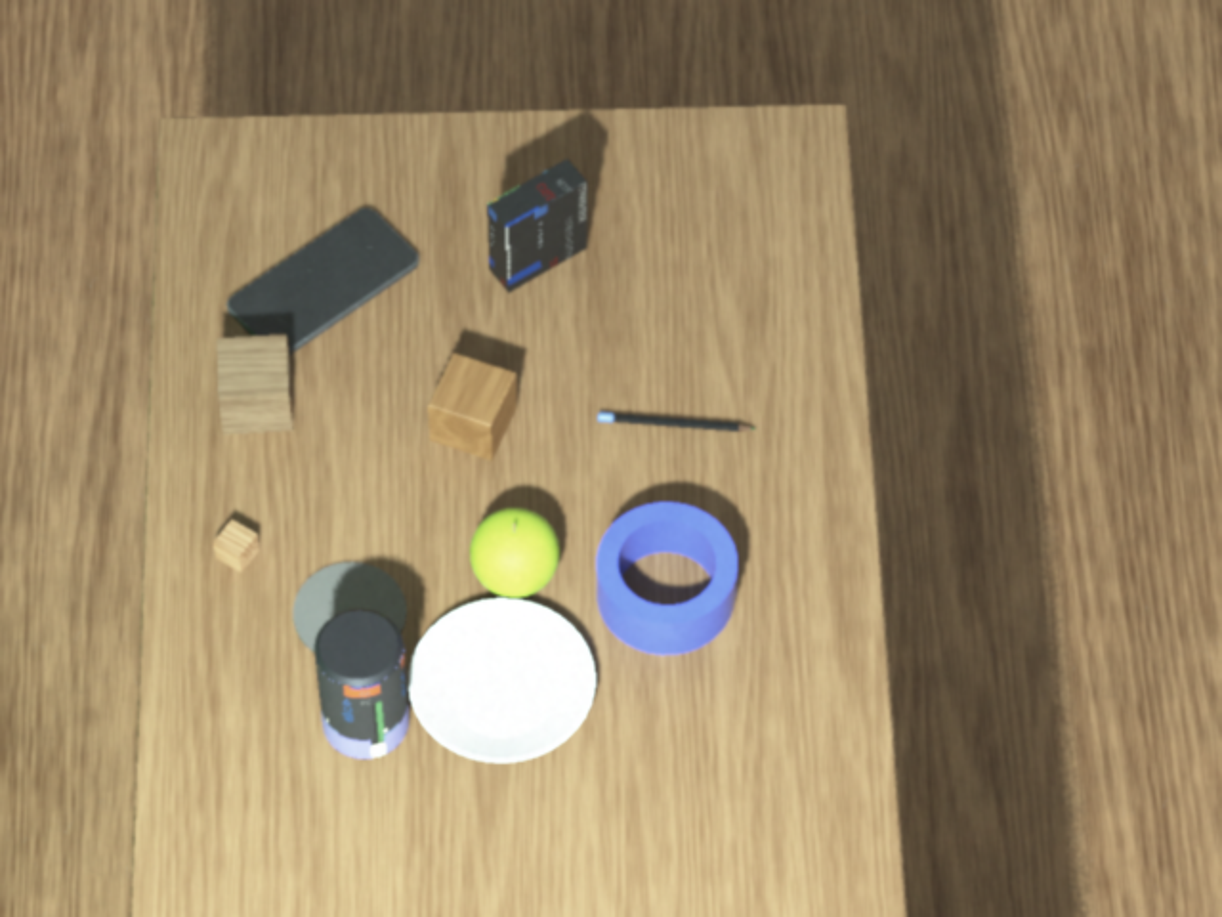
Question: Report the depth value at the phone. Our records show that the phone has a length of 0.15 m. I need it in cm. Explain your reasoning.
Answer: Real span = 15.0 cm (your figure)
Endpoints: (248, 334), (396, 232)
Span in the image = √((396 - 248)² + (334 - 232)²) = 180 px
Focal length ≈ 4140 px
Distance = focal length × real span / span in the image = 4140 × 15.0 / 180 = 345.0 cm
